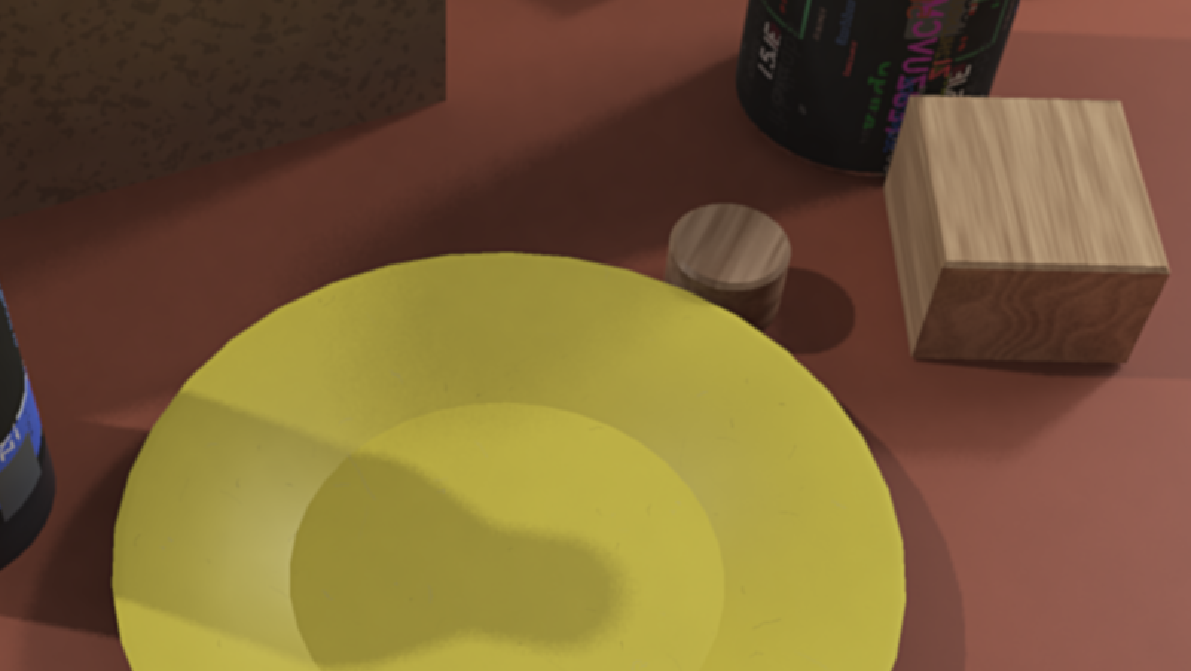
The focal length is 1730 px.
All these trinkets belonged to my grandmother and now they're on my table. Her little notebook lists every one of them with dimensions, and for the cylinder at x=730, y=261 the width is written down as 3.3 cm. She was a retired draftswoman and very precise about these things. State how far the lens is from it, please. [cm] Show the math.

Actual size = 3.3 cm (your figure)
Endpoints: (674, 227), (783, 284)
Size in pixels = √((783 − 674)² + (284 − 227)²) = 123 px
Distance from the camera = focal length × actual size / size in pixels = 1730 × 3.3 / 123 = 46.4 cm
